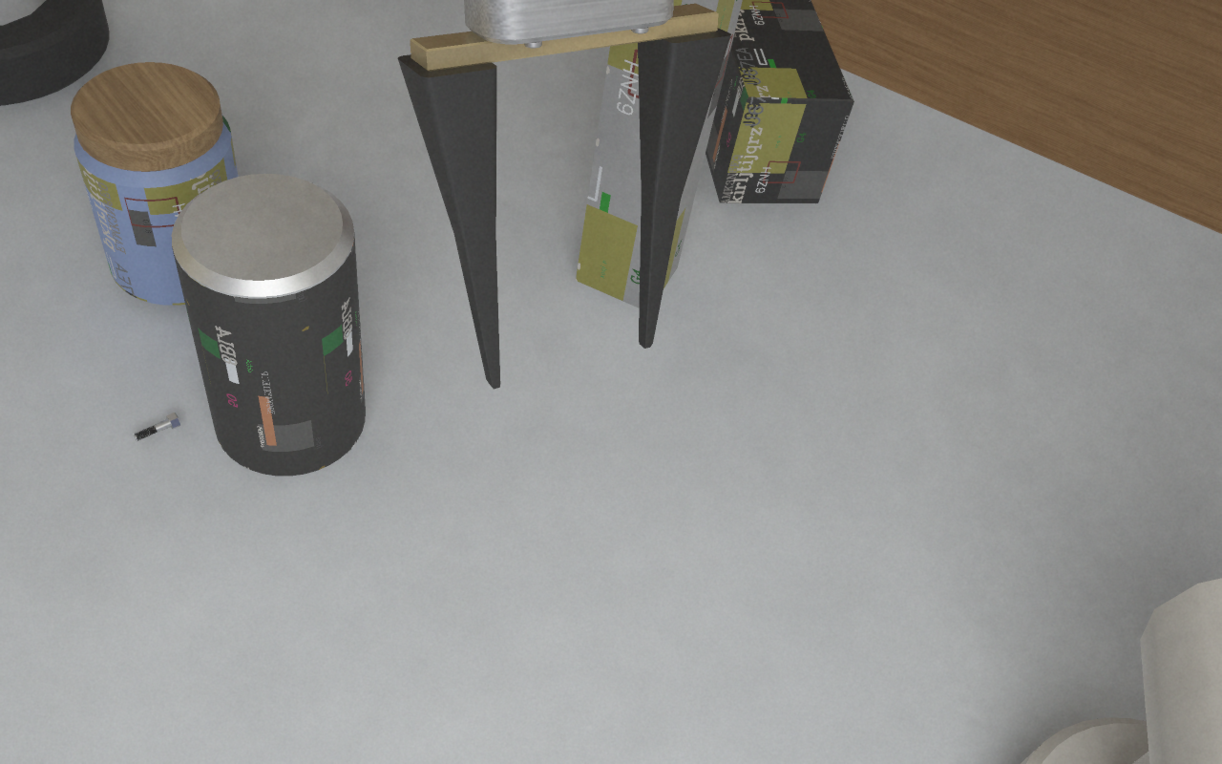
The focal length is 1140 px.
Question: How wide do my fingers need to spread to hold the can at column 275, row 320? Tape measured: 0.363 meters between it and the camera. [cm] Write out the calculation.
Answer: Distance = 36.3 cm (given)
Edge pixels: (195, 343), (358, 306)
Span in pixels = sqrt((358 - 195)^2 + (343 - 306)^2) = 167 px
Actual span = distance * span in pixels / focal length = 36.3 * 167 / 1140 = 5.3 cm
